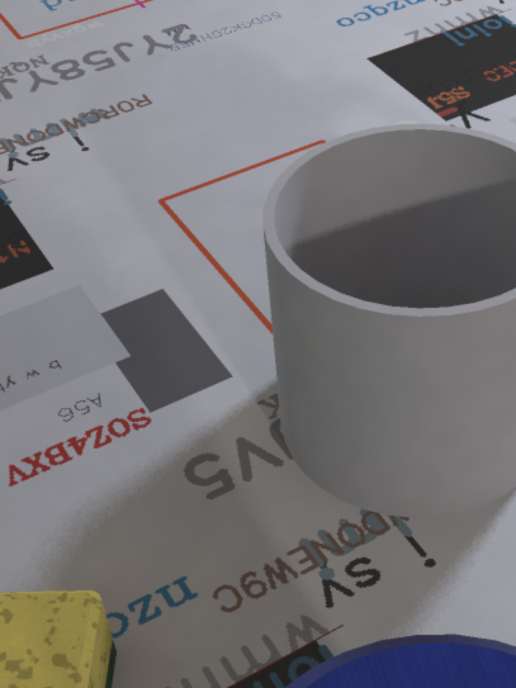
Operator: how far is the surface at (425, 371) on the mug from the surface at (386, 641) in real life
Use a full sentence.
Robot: Taking depth into account, the surface at (425, 371) on the mug and the surface at (386, 641) are 13.2 cm apart.
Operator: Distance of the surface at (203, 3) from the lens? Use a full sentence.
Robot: The distance between the lens and the surface at (203, 3) is 57.6 cm.
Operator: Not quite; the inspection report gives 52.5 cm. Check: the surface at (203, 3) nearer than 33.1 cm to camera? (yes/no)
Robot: no
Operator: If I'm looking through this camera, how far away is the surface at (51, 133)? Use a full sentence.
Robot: The camera depth at the surface at (51, 133) is 45.6 cm.
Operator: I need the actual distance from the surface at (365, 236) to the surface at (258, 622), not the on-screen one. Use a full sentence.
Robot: Measured in 3D, the distance from the surface at (365, 236) to the surface at (258, 622) is 11.4 cm.
